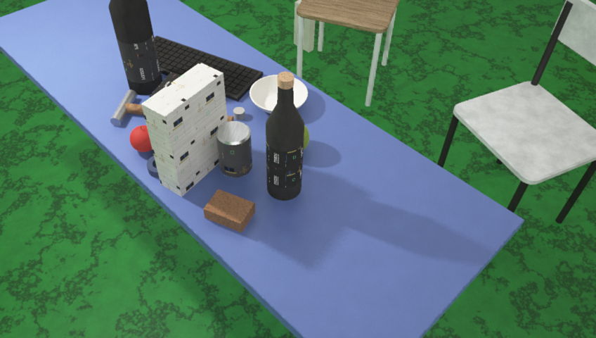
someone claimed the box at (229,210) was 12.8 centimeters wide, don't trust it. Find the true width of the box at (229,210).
9.3 centimeters

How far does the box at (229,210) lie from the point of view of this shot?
106.8 centimeters

